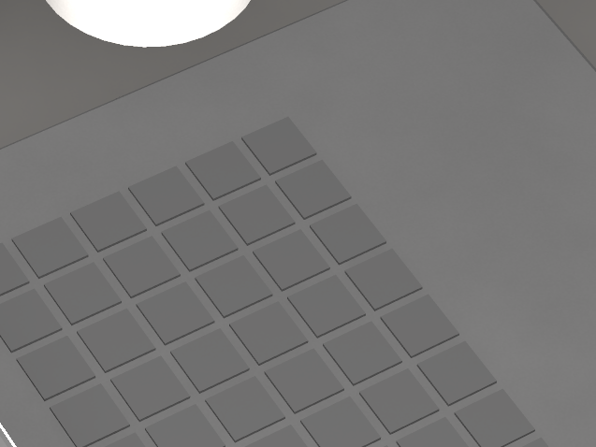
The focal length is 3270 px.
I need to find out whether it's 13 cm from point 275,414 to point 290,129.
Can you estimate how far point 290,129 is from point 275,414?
10.3 cm
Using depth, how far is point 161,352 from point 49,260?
4.5 cm
